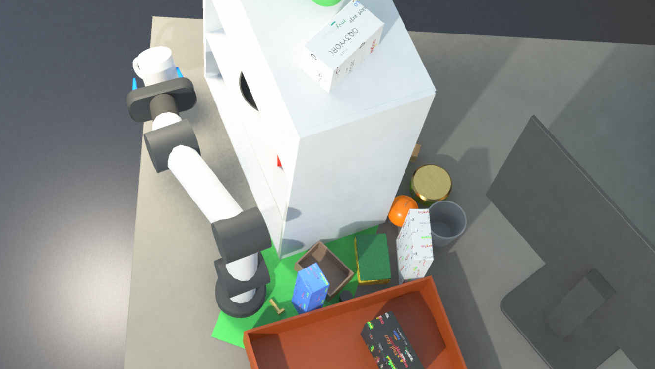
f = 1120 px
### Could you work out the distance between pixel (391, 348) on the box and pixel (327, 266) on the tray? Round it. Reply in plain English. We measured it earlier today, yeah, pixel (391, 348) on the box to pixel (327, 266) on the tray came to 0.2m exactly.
Taking depth into account, pixel (391, 348) on the box and pixel (327, 266) on the tray are 0.2m apart.

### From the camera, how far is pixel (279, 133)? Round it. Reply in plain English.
Pixel (279, 133) has a depth from the camera of 1.7m.

